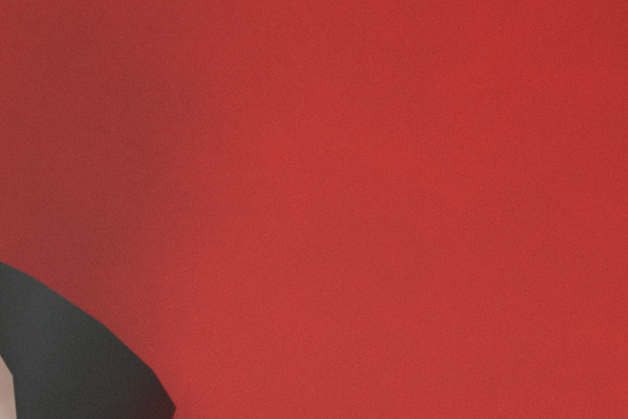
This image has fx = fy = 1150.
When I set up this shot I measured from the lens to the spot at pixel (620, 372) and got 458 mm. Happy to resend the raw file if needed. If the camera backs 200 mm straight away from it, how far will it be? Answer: 658 mm
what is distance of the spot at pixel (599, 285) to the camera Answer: approximately 479 mm
